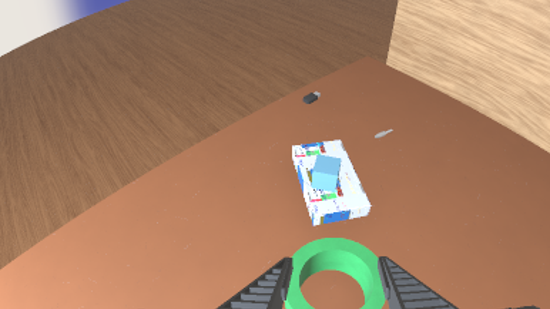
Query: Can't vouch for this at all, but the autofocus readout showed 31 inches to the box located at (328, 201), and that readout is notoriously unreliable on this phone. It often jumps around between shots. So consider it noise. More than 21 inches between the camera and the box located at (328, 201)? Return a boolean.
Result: False
